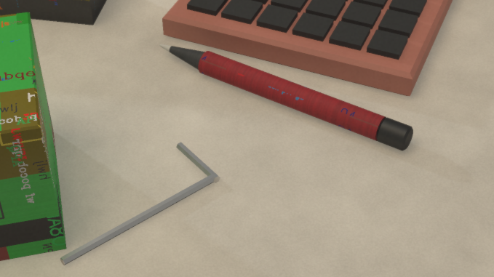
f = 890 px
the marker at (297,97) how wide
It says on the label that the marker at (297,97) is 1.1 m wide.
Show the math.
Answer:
1.1 m can't be right, so I'll go by the picture.
Depth ≈ 41.1 cm
Edge pixels: (281, 103), (289, 80)
Size in the image = √((289 − 281)² + (103 − 80)²) = 24 px
Physical size = depth × size in the image ÷ focal length = 41.1 × 24 ÷ 890 = 1.1 cm
